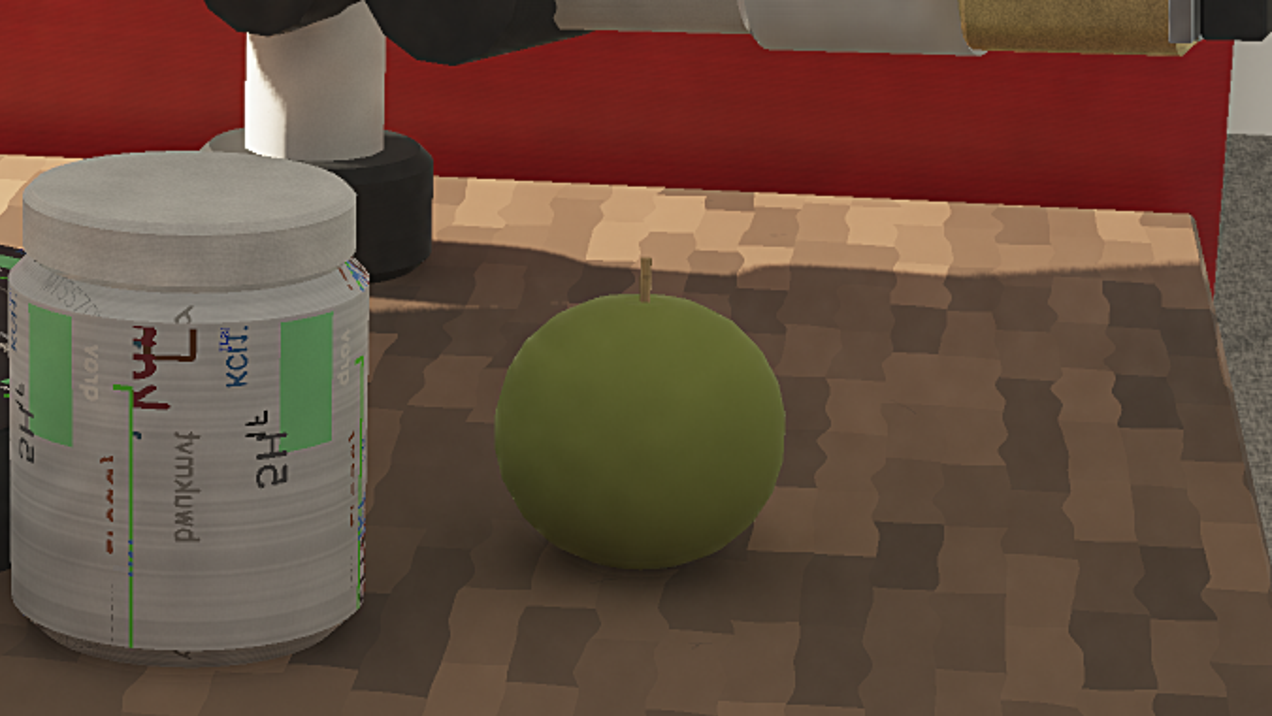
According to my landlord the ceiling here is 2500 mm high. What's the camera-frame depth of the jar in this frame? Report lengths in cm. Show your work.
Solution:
Physical size ≈ 7.6 cm
Edge pixels: (10, 408), (366, 408)
Apparent size = 366 - 10 = 356 px
Focal length ≈ 4100 px
Distance from the camera = focal length · physical size / apparent size = 4100 · 7.6 / 356 = 87.5 cm
